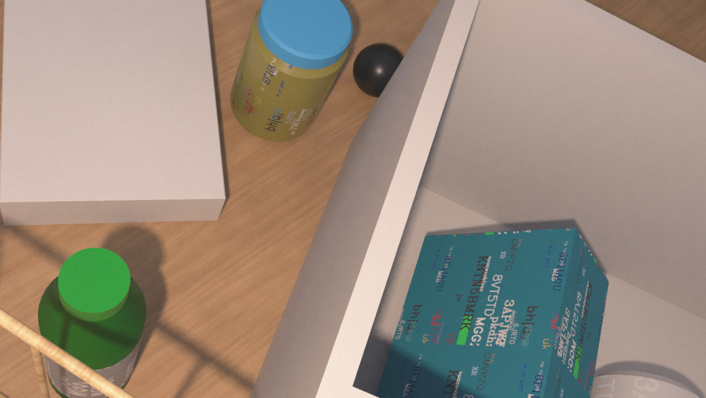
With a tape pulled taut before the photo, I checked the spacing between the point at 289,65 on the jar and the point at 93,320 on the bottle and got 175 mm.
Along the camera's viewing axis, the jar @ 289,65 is 390 mm out.
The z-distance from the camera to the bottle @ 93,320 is 267 mm.
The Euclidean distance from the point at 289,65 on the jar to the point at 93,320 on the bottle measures 175 mm.
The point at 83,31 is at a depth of 414 mm.
